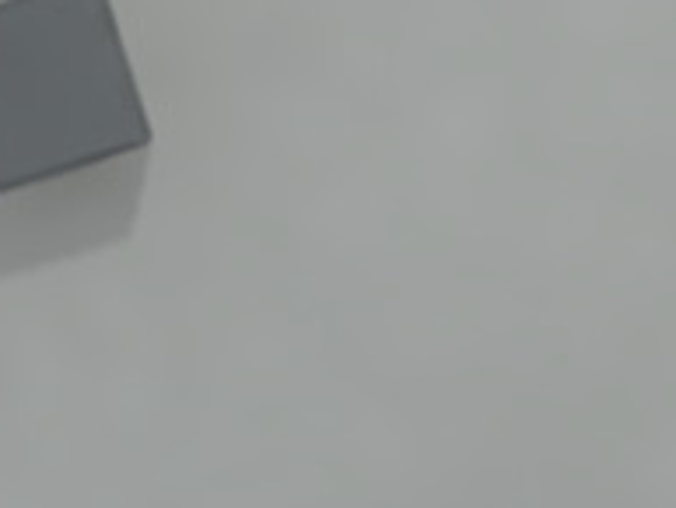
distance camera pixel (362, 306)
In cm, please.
Approximately 29.1 cm.
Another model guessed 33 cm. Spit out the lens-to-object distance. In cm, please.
Approximately 29.1 cm.
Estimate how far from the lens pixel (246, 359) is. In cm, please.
Approximately 29.1 cm.
